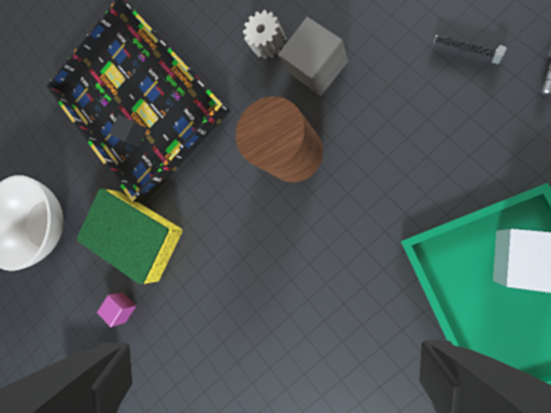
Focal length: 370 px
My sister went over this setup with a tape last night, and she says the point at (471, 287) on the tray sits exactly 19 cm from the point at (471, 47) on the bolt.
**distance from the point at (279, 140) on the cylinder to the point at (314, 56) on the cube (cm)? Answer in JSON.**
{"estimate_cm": 8.7}

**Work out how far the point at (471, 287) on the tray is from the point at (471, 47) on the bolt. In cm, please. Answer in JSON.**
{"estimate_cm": 19}

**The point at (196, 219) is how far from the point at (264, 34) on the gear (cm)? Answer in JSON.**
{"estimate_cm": 18.6}

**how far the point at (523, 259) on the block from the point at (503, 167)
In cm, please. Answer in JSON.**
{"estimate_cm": 8.1}

